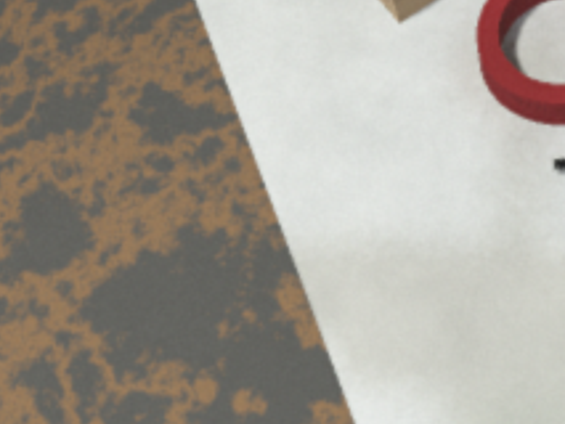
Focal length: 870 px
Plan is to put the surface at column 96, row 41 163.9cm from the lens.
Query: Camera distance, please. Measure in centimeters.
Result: 146.9 cm
